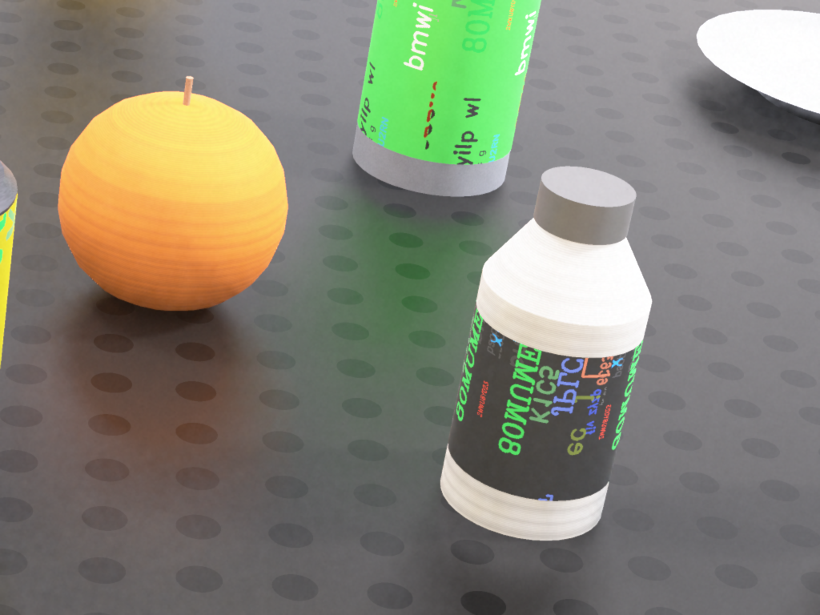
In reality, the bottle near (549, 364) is 2.1in wide.
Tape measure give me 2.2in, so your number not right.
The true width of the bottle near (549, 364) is 2.2in.
